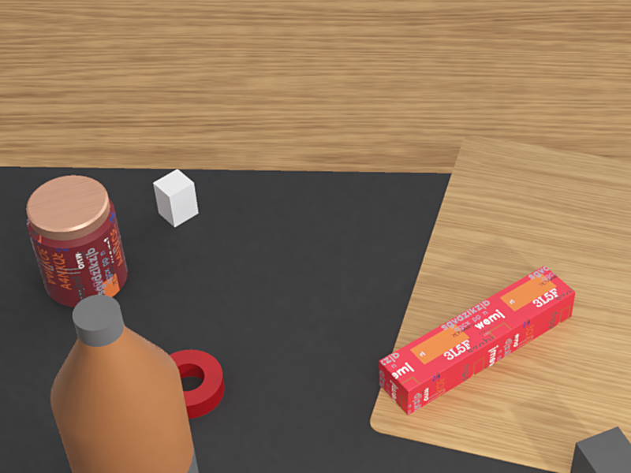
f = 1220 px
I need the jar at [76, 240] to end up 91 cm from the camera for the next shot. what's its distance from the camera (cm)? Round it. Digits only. 113
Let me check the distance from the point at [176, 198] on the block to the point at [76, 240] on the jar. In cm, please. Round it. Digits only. 15
